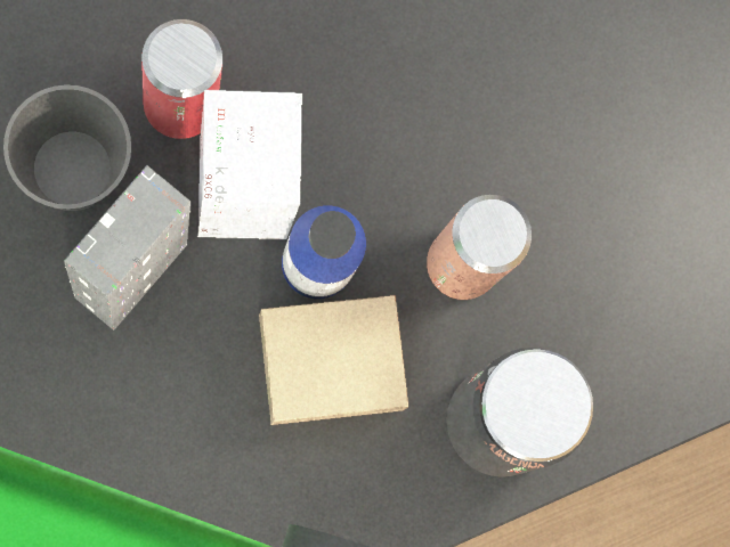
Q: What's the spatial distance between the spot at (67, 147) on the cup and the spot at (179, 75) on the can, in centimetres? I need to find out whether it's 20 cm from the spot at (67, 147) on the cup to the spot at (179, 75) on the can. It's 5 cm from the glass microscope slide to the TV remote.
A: about 15 cm
